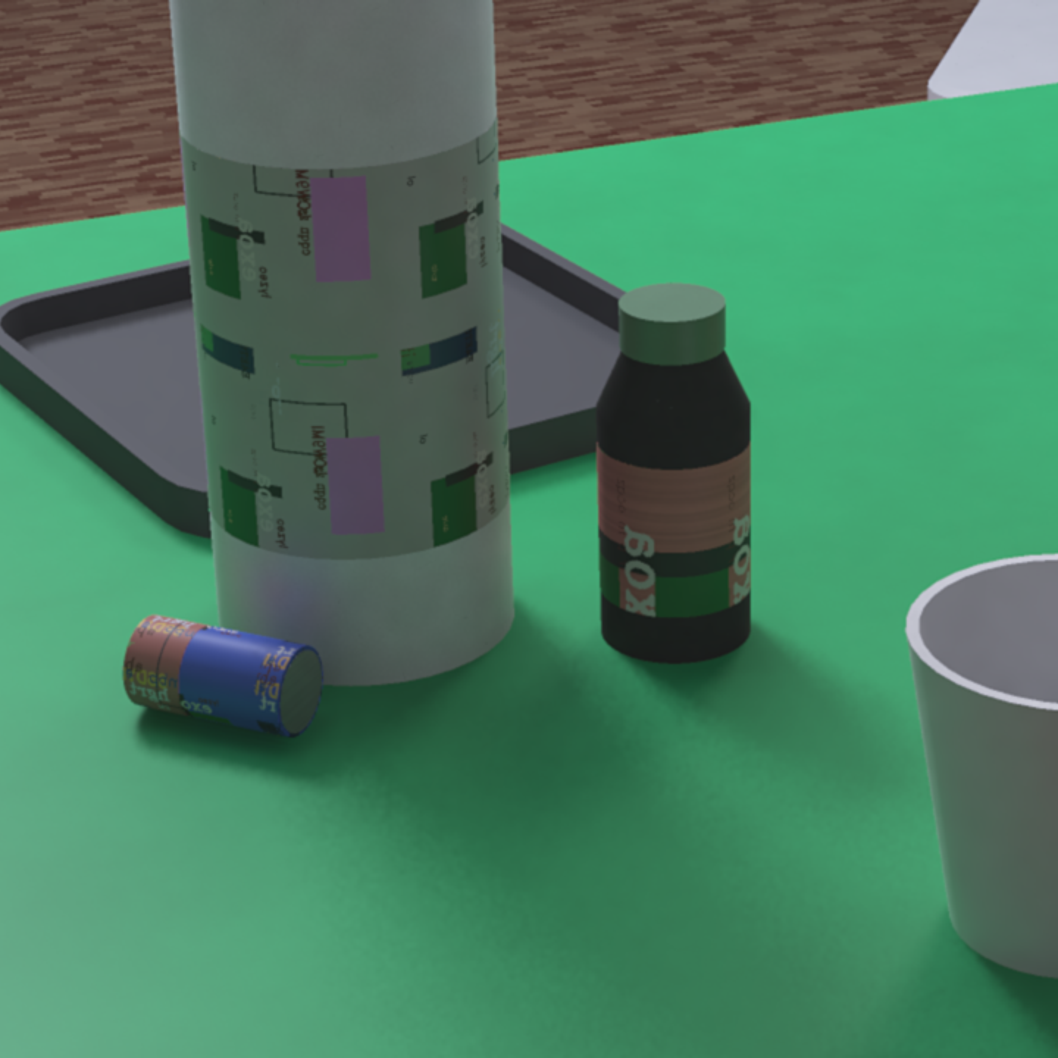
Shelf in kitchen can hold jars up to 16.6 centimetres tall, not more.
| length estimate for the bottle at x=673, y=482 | 10.9 centimetres |
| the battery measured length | 5.5 centimetres |
